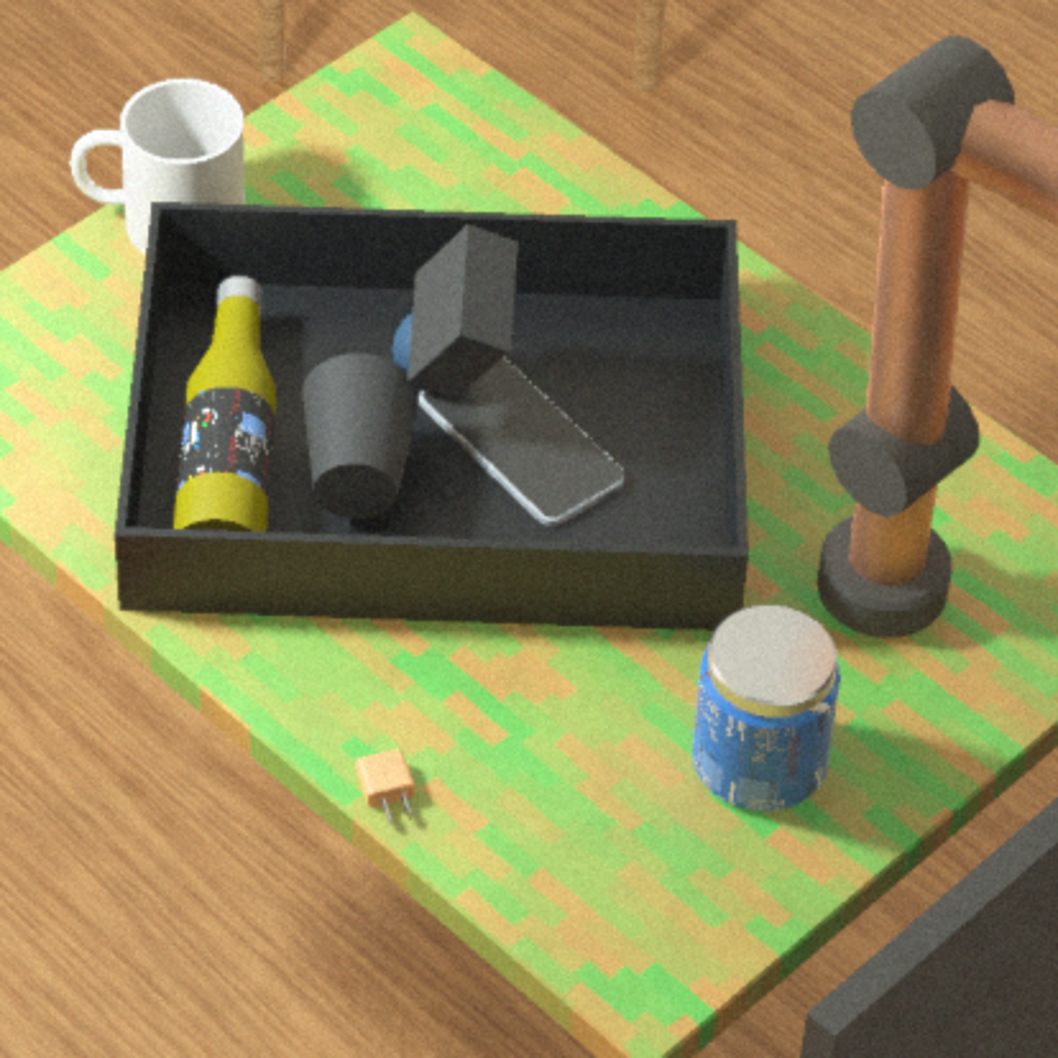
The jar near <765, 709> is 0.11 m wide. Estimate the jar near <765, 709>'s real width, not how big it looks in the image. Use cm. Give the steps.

Physical size = 11.0 cm (given)
There's nothing to calculate: the width is 11.0 cm.
